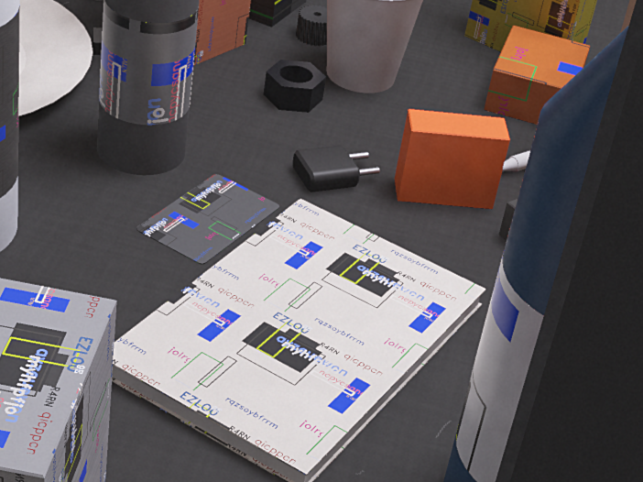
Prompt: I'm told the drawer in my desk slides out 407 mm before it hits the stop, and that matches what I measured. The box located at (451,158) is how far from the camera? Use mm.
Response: about 950 mm

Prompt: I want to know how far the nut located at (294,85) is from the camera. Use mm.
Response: about 1034 mm

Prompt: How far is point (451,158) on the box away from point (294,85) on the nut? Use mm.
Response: about 147 mm

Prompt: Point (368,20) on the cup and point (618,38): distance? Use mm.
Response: about 452 mm

